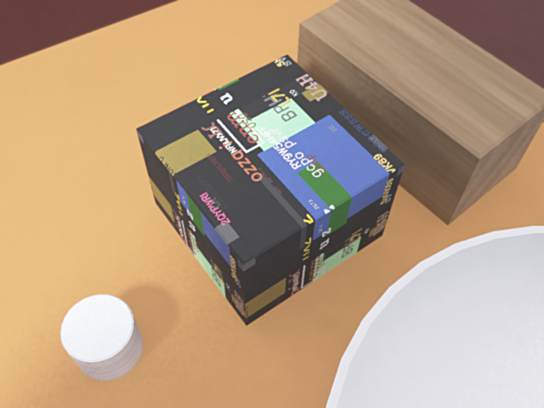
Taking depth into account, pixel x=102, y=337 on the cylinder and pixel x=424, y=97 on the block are 6.4 inches apart.
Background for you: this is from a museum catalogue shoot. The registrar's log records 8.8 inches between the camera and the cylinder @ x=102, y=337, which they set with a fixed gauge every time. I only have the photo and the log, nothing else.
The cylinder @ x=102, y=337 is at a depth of 8.8 inches.
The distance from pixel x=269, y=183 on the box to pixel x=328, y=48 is 3.4 inches.
